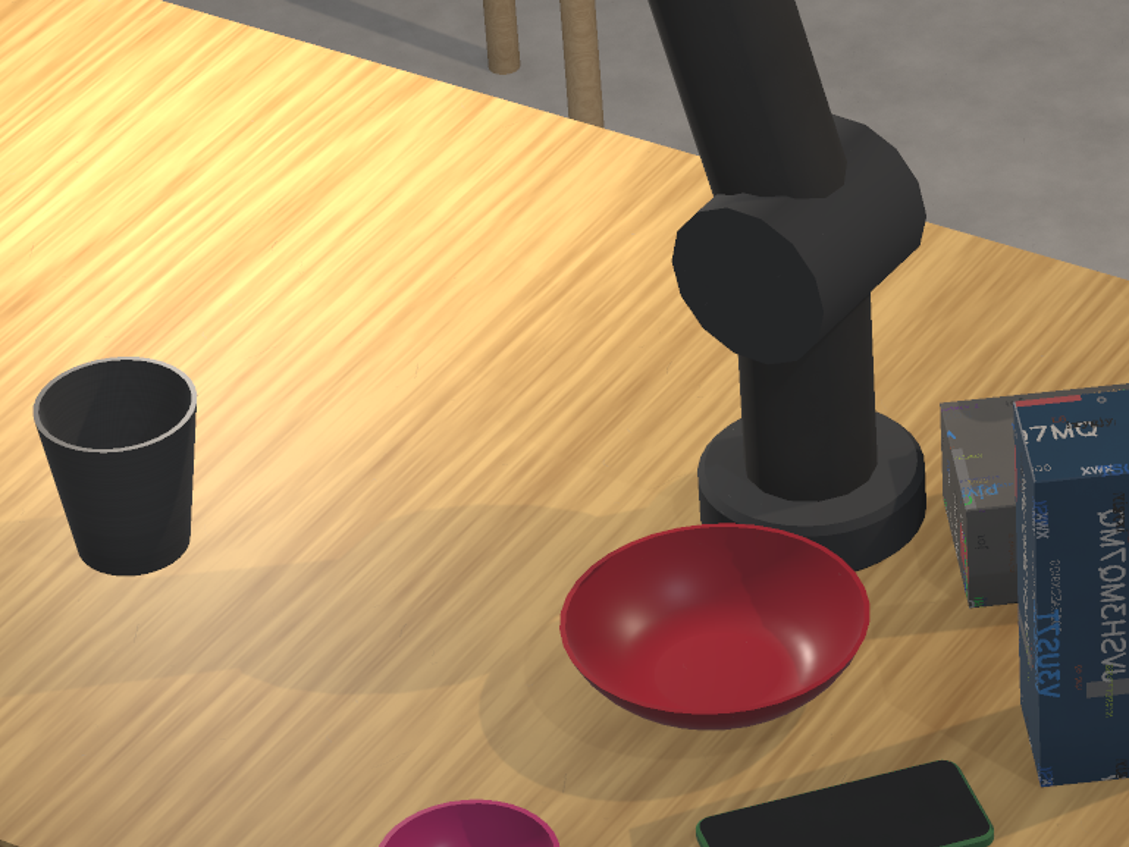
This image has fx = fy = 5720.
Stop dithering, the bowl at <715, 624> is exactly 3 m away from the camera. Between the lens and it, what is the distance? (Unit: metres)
3 m

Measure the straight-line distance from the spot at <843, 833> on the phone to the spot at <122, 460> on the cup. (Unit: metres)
approx. 0.4 m

